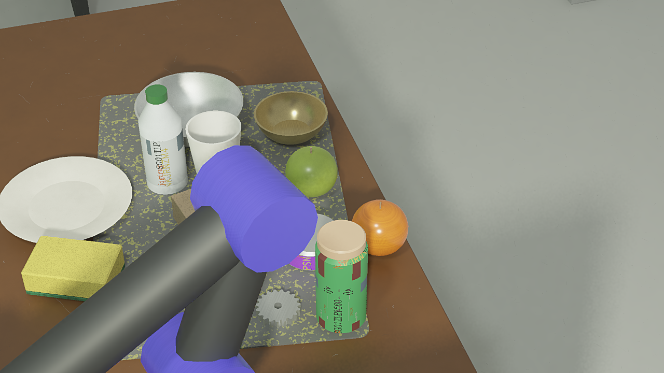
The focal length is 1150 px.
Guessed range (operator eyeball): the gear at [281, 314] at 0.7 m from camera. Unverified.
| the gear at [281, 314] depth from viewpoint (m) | 1.48 |
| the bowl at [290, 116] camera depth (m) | 1.8 |
